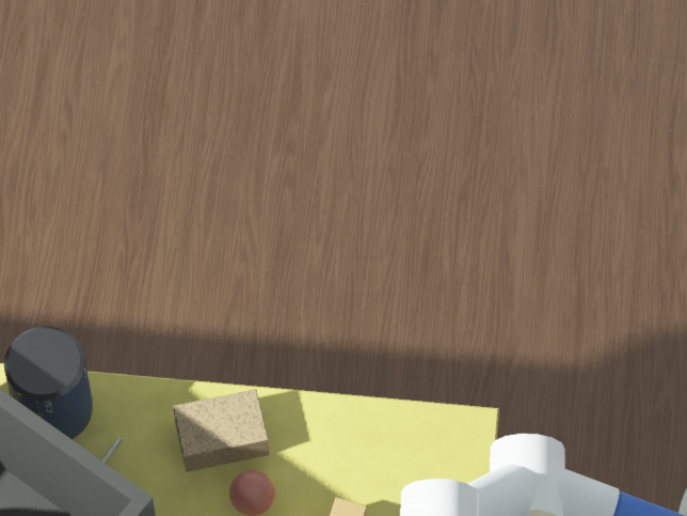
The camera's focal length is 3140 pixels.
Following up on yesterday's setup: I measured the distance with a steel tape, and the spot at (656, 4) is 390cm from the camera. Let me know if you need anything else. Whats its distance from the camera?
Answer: 390cm
